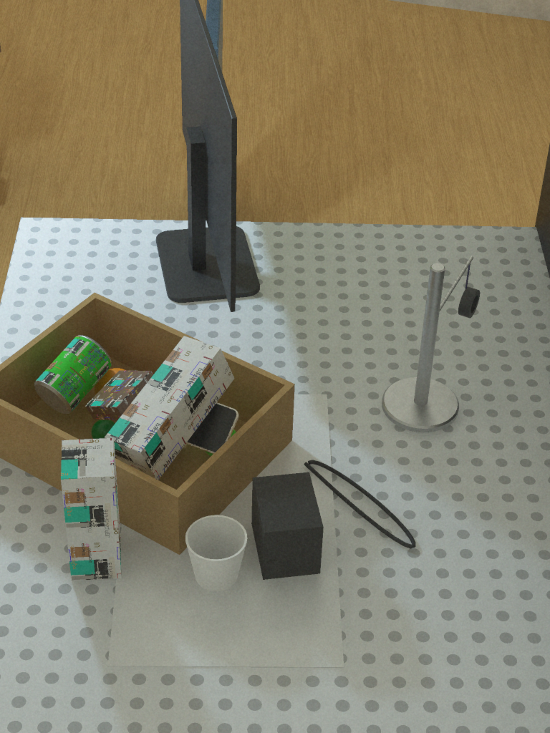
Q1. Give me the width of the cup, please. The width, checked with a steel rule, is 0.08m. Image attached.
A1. 0.08m

